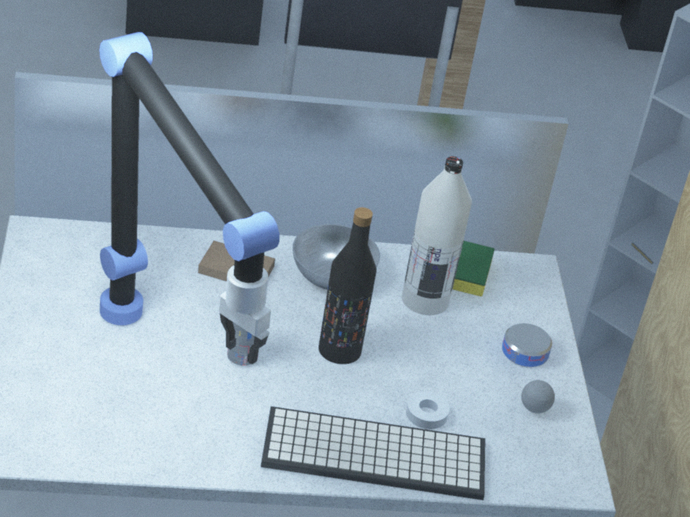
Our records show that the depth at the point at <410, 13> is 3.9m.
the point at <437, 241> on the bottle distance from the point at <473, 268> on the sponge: 0.2m.
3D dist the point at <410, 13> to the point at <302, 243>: 1.2m.
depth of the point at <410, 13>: 3.9m.
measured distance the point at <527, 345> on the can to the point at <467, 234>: 0.5m.
